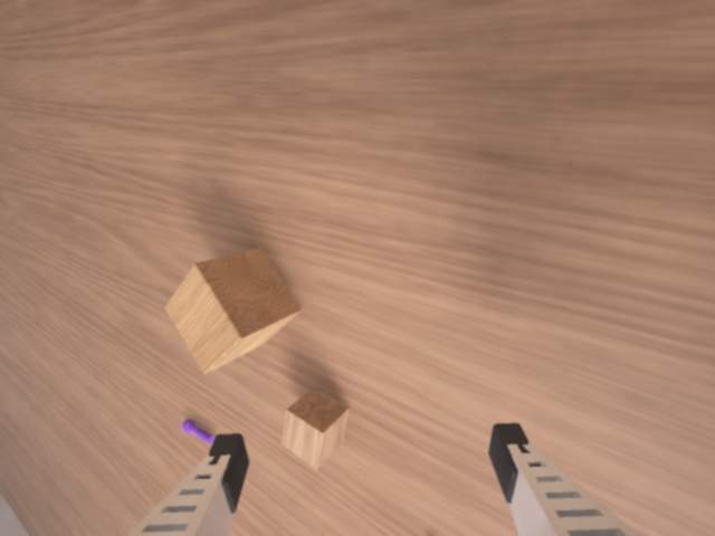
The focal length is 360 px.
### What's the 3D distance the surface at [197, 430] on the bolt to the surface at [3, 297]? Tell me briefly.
About 0.441 m, straight-line.

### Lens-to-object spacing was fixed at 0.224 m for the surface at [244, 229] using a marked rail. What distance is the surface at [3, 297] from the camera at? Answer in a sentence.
The depth is 0.529 m.

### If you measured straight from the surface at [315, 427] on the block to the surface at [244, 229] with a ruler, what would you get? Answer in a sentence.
It comes to 0.124 m.

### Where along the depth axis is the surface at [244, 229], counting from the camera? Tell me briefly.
0.224 m, going by the figure you gave.

